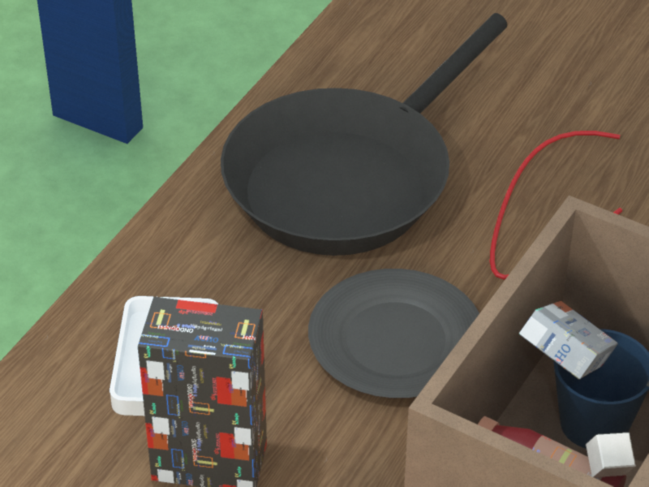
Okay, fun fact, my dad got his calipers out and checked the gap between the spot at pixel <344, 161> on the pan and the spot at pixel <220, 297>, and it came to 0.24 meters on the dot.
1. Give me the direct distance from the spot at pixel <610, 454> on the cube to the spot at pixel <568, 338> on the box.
~0.12 meters
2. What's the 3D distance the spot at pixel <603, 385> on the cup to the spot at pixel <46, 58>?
~1.85 meters
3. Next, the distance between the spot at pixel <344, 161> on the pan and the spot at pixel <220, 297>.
0.24 meters
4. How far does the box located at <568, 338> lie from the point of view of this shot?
~1.52 meters
